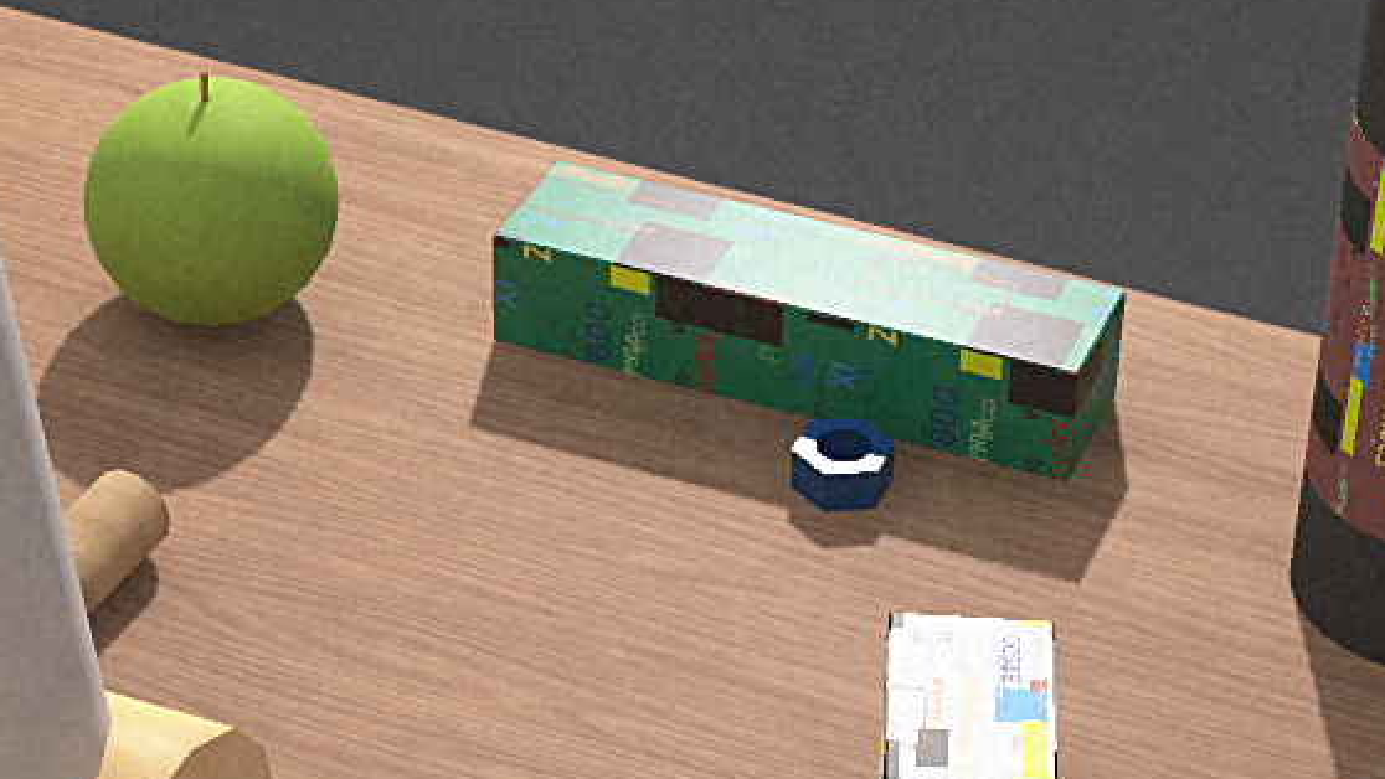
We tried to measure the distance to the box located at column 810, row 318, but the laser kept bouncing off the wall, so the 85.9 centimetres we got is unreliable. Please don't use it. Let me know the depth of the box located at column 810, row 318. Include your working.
Actual span ≈ 5.7 cm
Edge pixels: (780, 410), (826, 225)
Span in pixels = √((826 − 780)² + (410 − 225)²) = 191 px
Focal length ≈ 3850 px
Depth = focal length × actual span / span in pixels = 3850 × 5.7 / 191 = 114.9 cm
